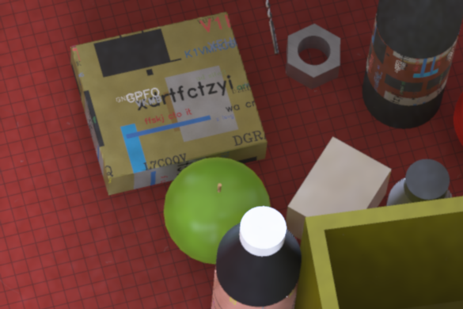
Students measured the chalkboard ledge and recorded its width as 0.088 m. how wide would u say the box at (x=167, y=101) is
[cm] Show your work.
Distance ≈ 201.7 cm
Edge pixels: (87, 121), (248, 83)
Span in the image = √((248 − 87)² + (121 − 83)²) = 165 px
Focal length ≈ 2790 px
Physical span = distance × span in the image ÷ focal length = 201.7 × 165 ÷ 2790 = 11.9 cm
